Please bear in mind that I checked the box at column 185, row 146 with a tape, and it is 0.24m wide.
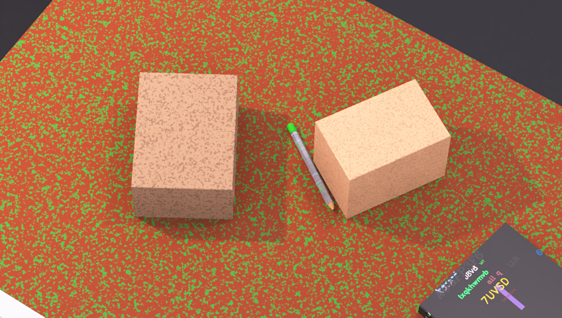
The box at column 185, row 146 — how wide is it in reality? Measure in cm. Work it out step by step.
Physical size ≈ 24.0 cm (your figure)
No estimate is needed, so the answer is 24.0 cm.
